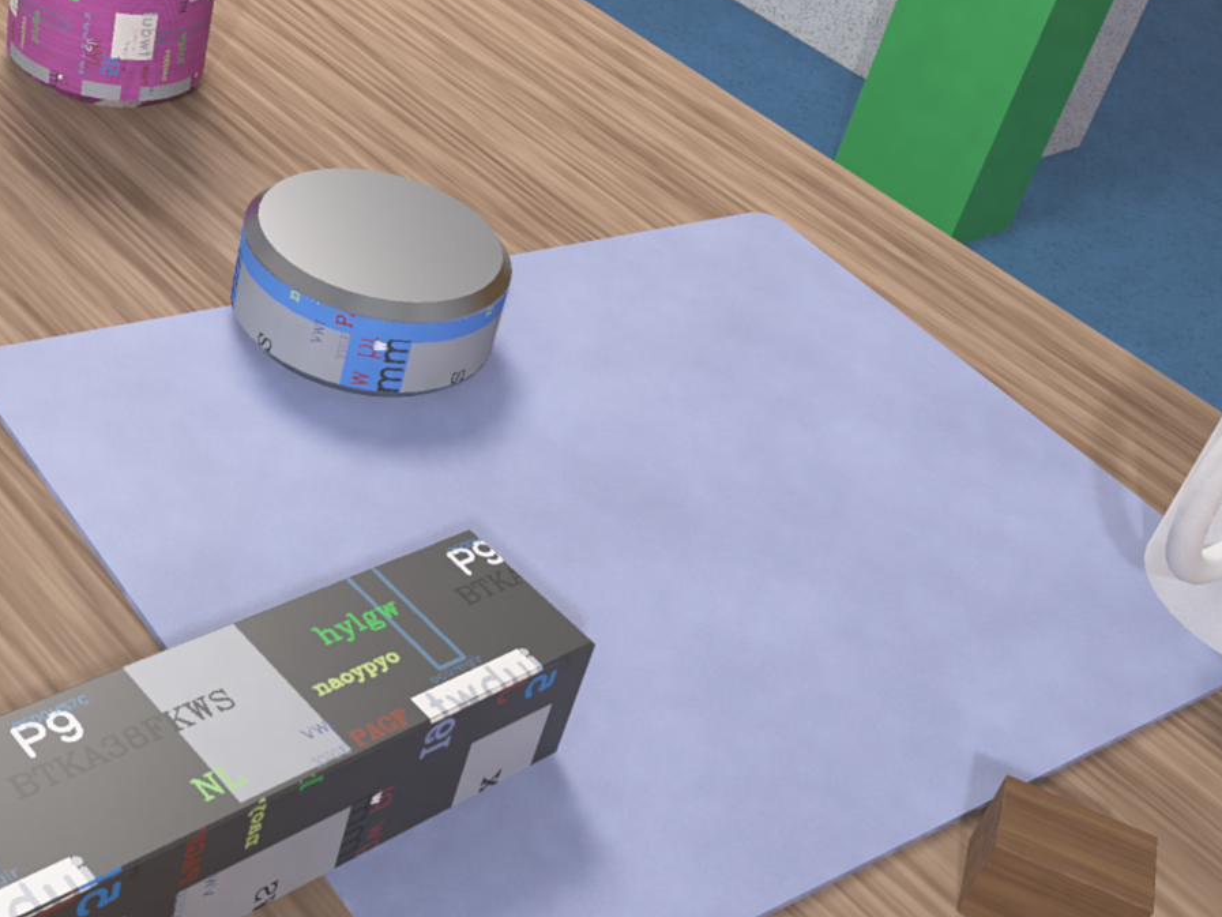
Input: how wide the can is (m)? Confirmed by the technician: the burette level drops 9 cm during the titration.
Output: 0.081 meters
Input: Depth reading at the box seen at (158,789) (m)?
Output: 0.36 meters
